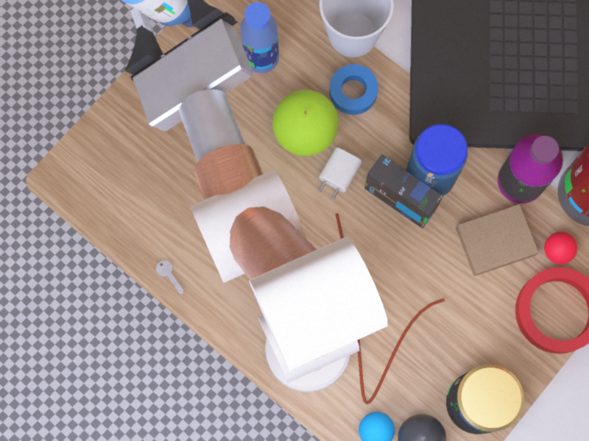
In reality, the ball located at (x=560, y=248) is 4 cm wide.
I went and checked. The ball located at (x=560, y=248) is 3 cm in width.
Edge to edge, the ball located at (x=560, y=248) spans 3 cm.
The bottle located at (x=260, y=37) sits 103 cm from the camera.
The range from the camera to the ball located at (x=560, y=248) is 104 cm.
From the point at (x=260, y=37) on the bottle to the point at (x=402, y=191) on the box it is 20 cm.
